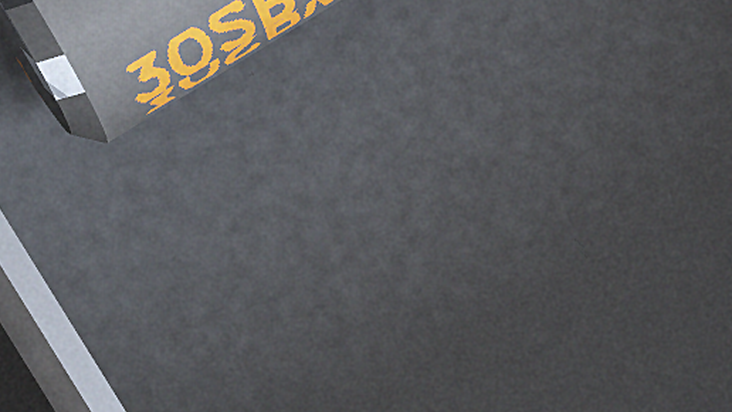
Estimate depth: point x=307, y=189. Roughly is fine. 1.7 m, roughly.
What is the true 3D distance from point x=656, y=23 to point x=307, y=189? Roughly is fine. Close to 0.1 m.
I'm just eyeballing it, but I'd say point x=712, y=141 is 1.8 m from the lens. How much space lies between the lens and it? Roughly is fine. That's 1.7 m.
